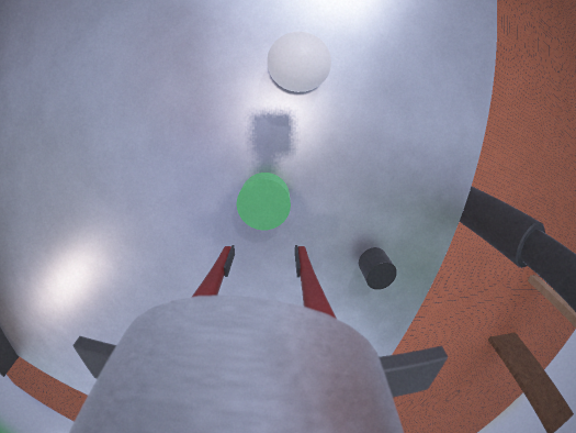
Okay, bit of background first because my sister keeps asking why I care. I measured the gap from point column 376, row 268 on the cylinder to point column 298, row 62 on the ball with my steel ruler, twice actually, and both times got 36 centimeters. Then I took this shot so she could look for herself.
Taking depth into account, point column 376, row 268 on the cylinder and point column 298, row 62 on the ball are 36 centimeters apart.
